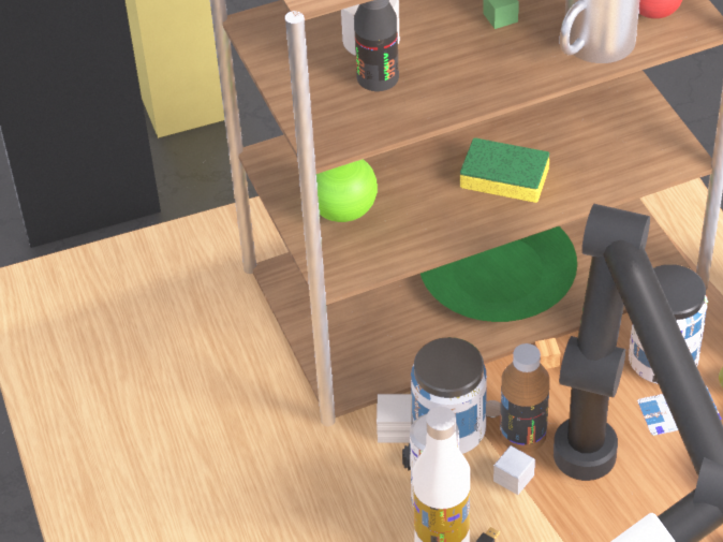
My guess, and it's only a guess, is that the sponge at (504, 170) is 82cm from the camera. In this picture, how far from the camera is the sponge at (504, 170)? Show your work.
Physical size: about 9.5 cm
Endpoints: (464, 161), (545, 177)
Size in the image = sqrt((545 - 464)^2 + (177 - 161)^2) = 83 px
Focal length: about 1840 px
Distance from the camera = focal length * physical size / size in the image = 1840 * 9.5 / 83 = 210.6 cm
